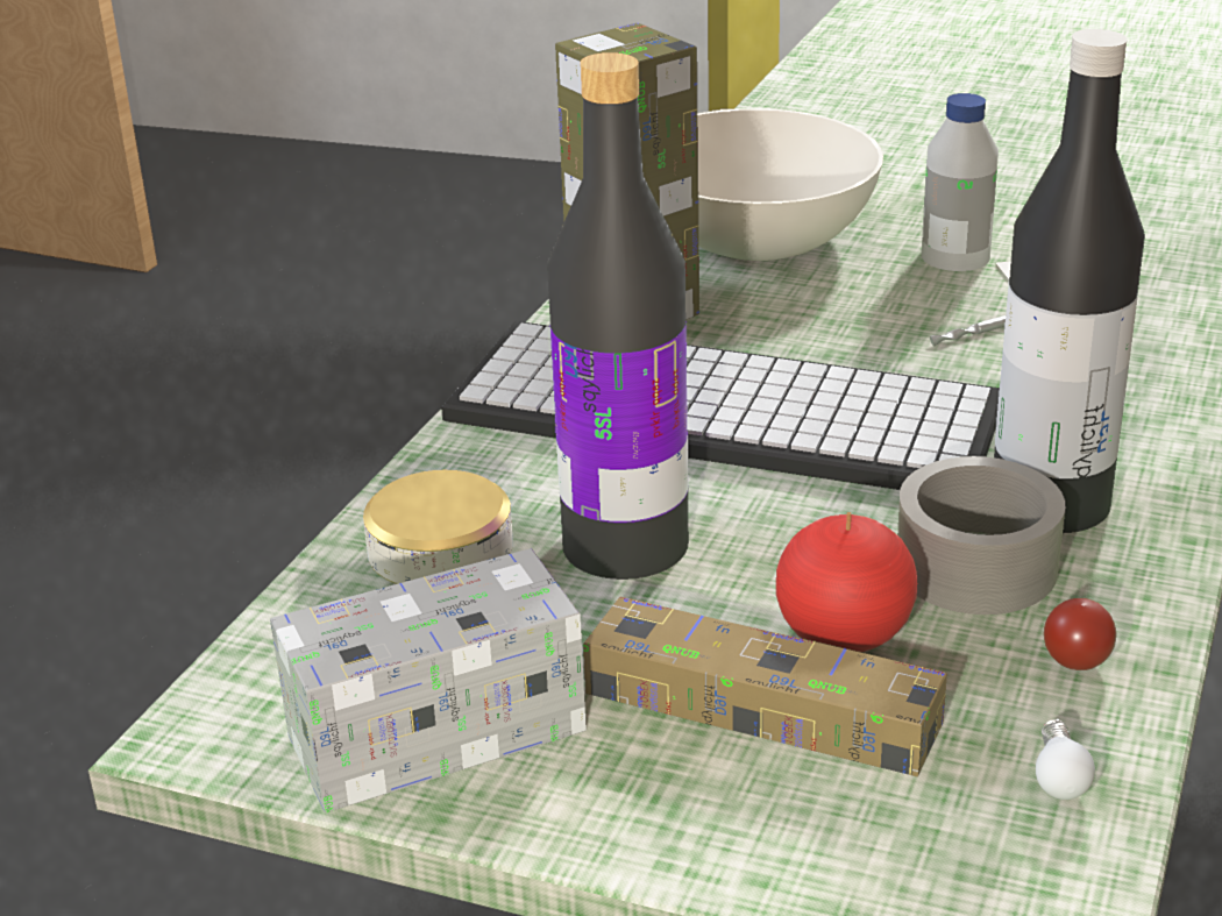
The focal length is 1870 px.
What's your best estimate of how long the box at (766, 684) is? roughly 19.1 cm
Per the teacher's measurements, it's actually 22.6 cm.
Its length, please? 22.6 cm
